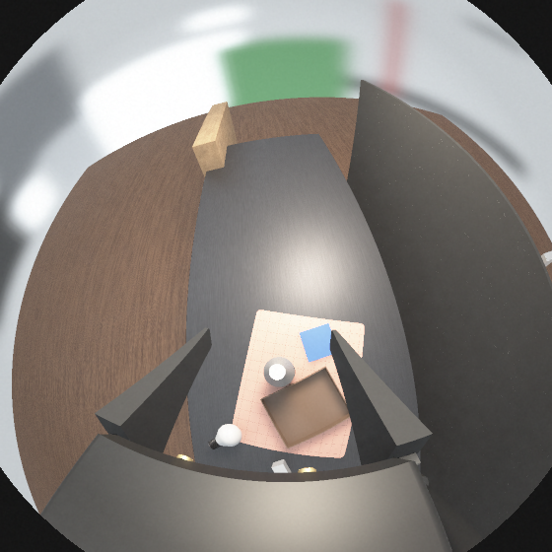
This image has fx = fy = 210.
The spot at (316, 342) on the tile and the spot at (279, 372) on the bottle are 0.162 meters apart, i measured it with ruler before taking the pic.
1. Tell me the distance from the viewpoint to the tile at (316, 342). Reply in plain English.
The tile at (316, 342) is at a depth of 0.475 meters.
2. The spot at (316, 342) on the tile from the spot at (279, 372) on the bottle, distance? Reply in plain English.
Going straight from the spot at (316, 342) on the tile to the spot at (279, 372) on the bottle covers 0.162 meters.
